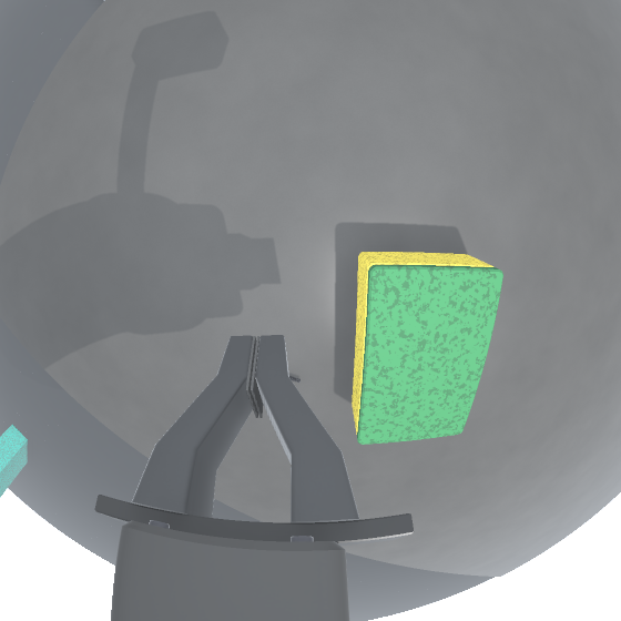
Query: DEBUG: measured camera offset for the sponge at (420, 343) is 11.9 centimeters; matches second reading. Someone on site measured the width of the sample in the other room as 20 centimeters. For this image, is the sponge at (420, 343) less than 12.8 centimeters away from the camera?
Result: yep
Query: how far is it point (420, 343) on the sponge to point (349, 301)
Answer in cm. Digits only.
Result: 4.4
